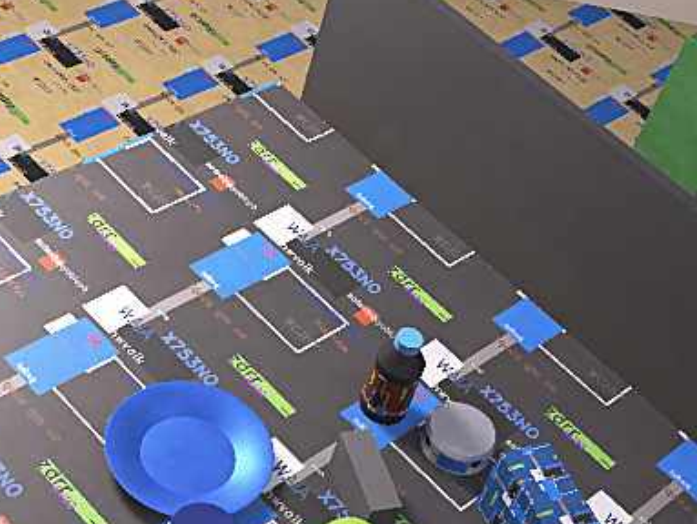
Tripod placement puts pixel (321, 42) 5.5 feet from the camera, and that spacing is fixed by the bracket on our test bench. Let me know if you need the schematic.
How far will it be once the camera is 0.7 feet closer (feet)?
4.8
